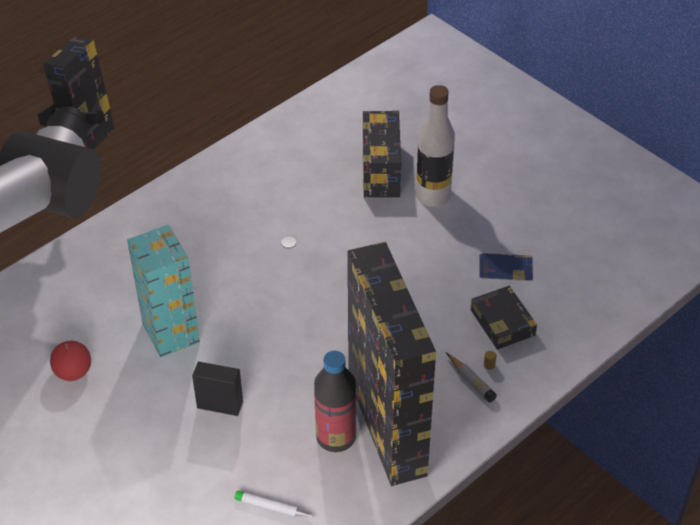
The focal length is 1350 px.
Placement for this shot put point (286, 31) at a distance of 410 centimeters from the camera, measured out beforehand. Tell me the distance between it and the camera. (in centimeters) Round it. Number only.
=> 410
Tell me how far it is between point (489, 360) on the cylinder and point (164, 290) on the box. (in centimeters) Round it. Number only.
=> 50
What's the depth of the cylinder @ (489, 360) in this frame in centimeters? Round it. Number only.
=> 203
